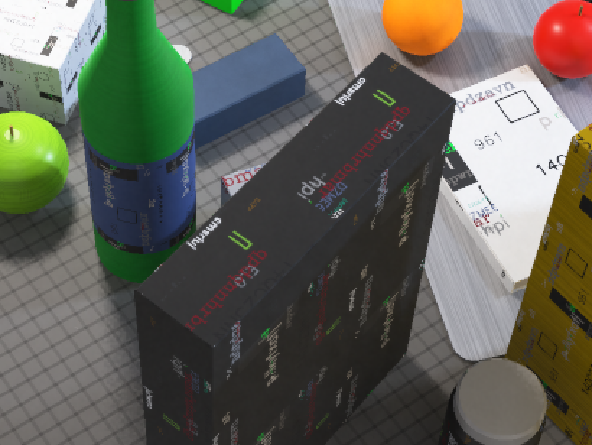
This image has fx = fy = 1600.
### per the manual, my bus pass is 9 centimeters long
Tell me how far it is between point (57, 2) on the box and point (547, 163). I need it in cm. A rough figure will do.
It's about 40 centimeters.

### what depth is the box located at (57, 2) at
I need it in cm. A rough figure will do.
Its depth is about 124 centimeters.

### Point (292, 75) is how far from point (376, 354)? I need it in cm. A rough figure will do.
Straight line: 27 centimeters.

